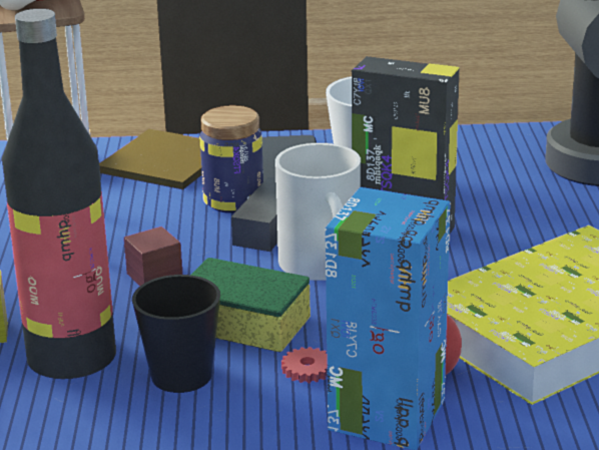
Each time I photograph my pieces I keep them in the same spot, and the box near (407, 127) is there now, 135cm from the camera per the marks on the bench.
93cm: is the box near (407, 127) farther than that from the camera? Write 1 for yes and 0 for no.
1
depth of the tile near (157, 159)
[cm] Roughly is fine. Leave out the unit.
157
